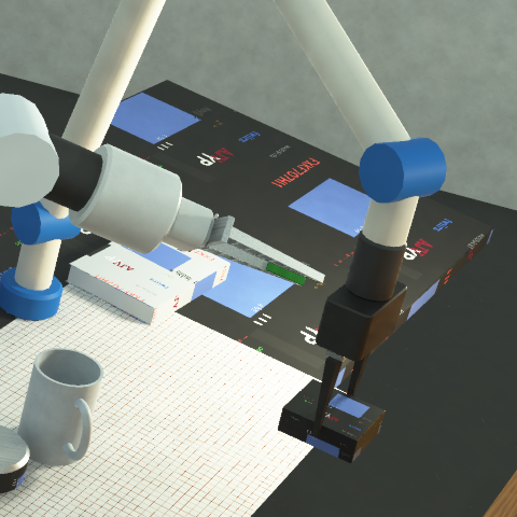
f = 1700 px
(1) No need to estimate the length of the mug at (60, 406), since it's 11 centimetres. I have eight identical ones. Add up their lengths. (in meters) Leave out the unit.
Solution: 0.88
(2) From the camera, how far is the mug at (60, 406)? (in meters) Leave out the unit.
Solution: 1.56
